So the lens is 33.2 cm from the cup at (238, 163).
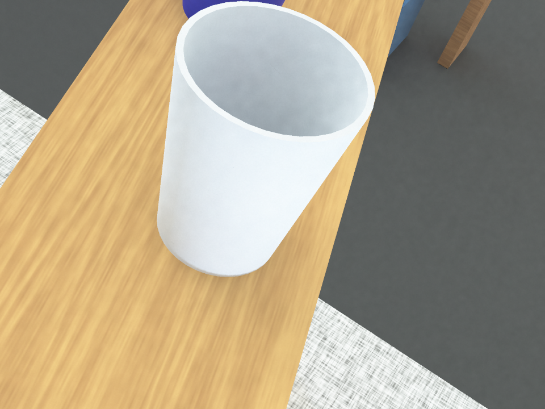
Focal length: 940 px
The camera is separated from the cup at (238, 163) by 33.2 cm.
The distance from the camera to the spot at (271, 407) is 35.8 cm.
